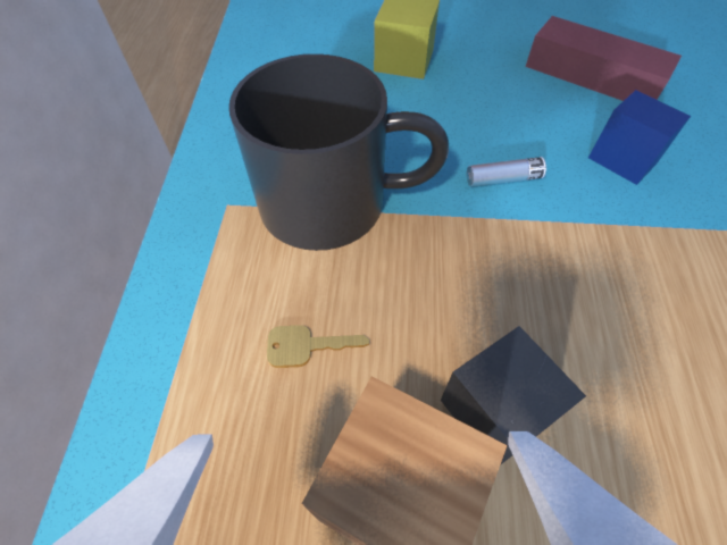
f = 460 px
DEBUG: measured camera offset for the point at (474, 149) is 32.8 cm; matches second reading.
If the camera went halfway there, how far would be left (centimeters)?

16.4

